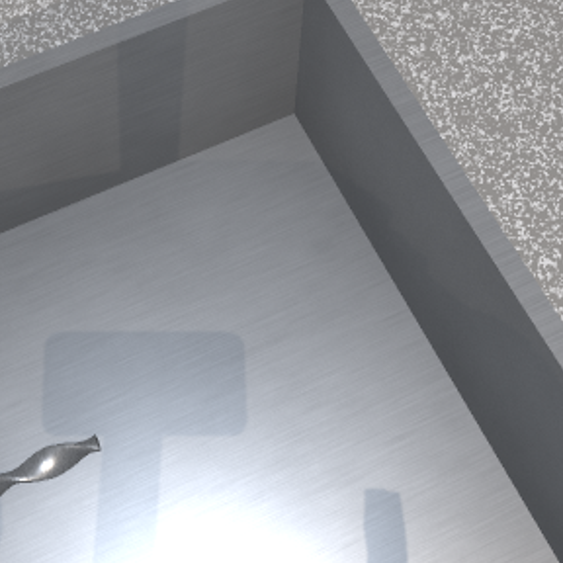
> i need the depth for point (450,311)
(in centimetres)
~20.1cm
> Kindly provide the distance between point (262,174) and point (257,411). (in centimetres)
~7.7cm
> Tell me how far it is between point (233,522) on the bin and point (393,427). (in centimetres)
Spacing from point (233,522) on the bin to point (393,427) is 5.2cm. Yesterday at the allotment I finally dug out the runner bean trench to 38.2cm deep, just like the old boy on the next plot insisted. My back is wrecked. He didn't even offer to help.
5.2cm
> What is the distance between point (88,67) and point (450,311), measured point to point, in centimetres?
~11.1cm
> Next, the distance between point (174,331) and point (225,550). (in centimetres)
~6.5cm
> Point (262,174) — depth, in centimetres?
~24.5cm
